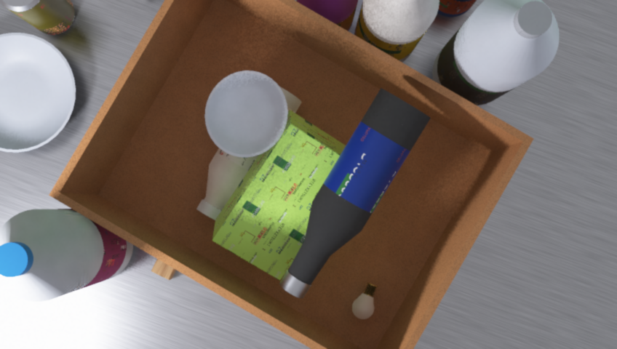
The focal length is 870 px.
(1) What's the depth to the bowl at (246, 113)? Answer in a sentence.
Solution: The z-distance from the camera to the bowl at (246, 113) is 37.9 inches.
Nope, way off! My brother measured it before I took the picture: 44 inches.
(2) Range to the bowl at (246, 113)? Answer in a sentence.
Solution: Seen from the camera, the bowl at (246, 113) lies at a depth of 44 inches.
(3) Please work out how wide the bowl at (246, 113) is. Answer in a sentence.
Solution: The width of the bowl at (246, 113) is 4.2 inches.
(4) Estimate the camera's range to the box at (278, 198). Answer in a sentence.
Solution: The distance between the lens and the box at (278, 198) is 43.1 inches.
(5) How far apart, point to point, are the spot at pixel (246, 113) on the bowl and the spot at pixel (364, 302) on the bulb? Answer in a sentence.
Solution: Between the spot at pixel (246, 113) on the bowl and the spot at pixel (364, 302) on the bulb, the distance is 12.2 inches.
